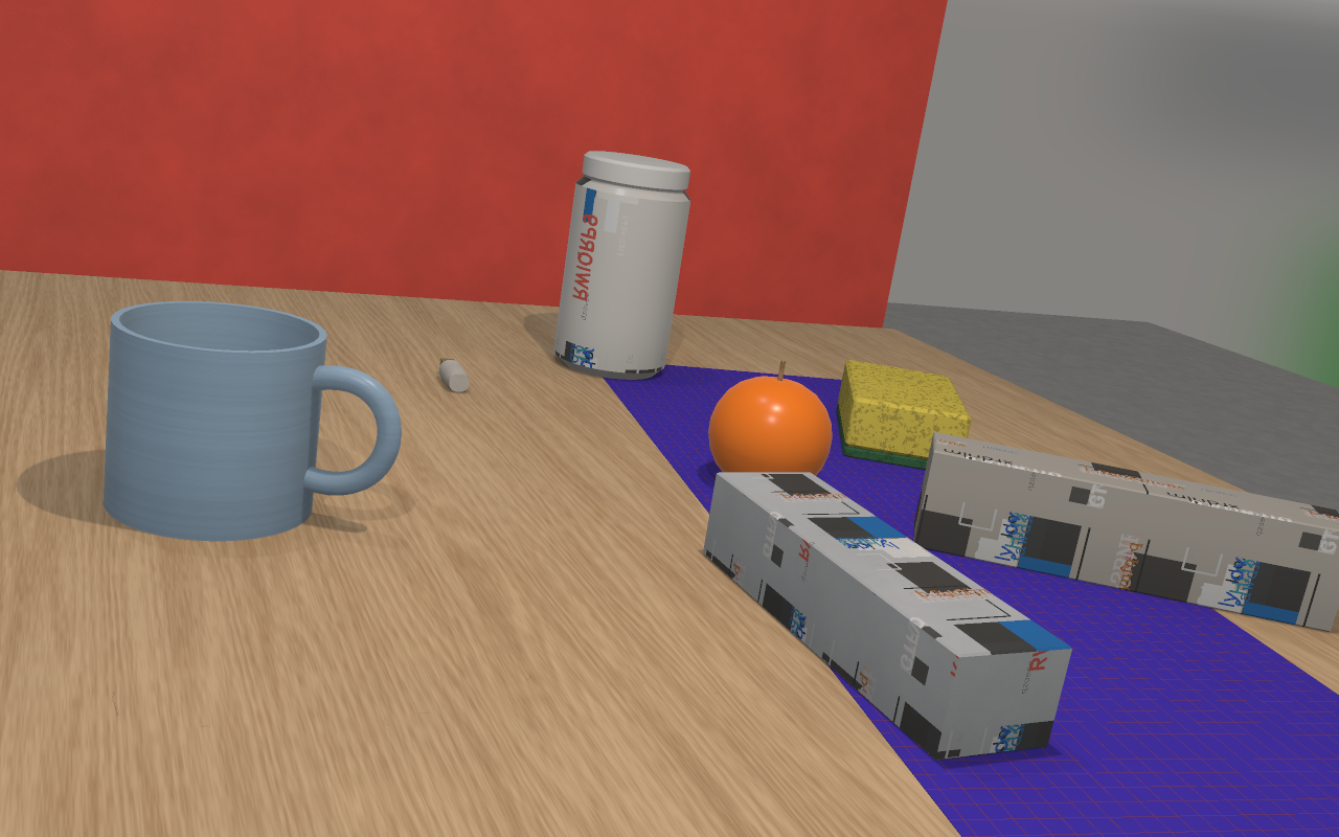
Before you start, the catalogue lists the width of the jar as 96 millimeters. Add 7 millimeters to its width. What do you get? 103 millimeters
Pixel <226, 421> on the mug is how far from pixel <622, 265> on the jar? 494 millimeters
